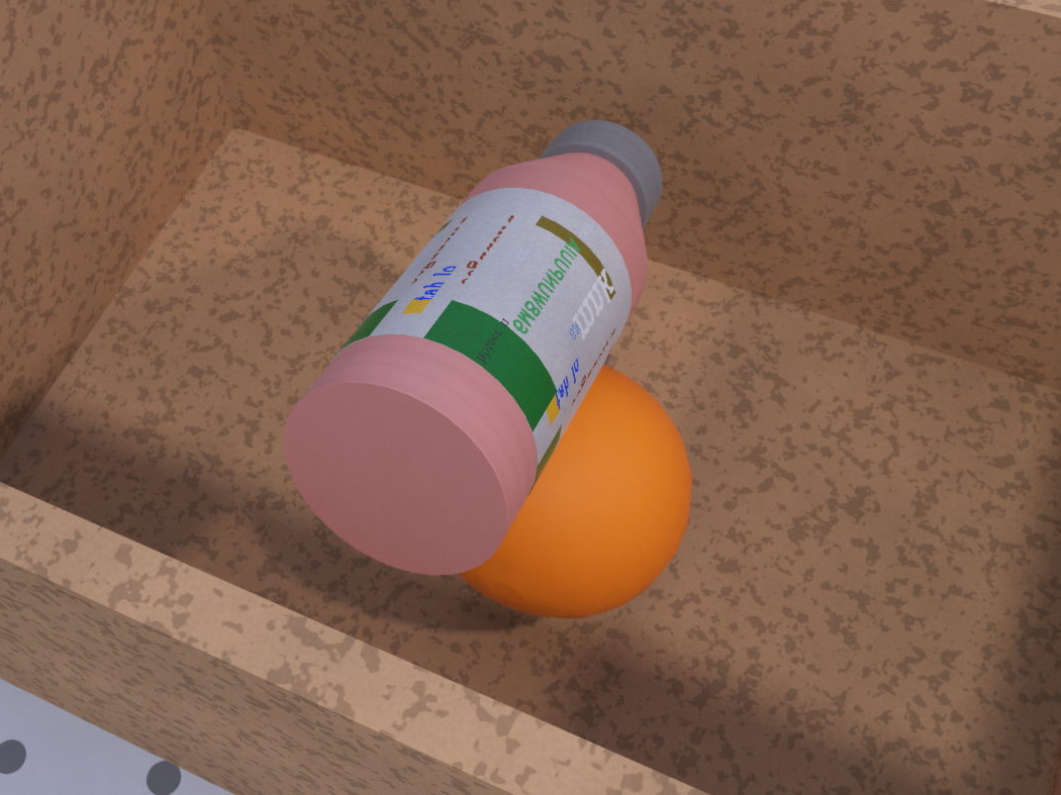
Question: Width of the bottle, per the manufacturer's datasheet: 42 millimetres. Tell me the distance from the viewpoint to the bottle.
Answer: 226 millimetres.

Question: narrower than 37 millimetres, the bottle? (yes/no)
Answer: No.

